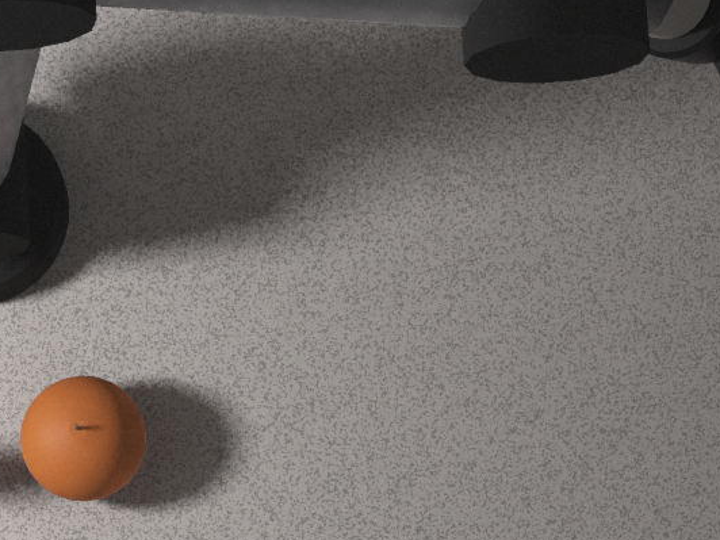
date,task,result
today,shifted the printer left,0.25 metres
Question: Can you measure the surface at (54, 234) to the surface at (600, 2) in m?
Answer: 0.63

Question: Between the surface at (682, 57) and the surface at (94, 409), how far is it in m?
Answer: 0.5

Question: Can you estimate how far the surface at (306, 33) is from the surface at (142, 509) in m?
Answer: 0.31

